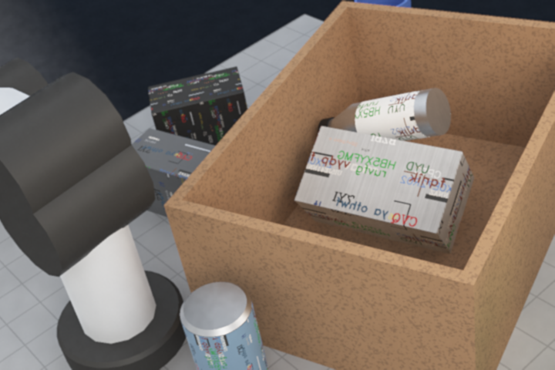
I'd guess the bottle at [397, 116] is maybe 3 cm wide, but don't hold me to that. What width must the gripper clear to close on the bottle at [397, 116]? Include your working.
Depth ≈ 97.8 cm
Edge pixels: (380, 99), (387, 137)
Apparent size = √((387 - 380)² + (137 - 99)²) = 39 px
Focal length ≈ 880 px
Real size = depth × apparent size / focal length = 97.8 × 39 / 880 = 4.3 cm
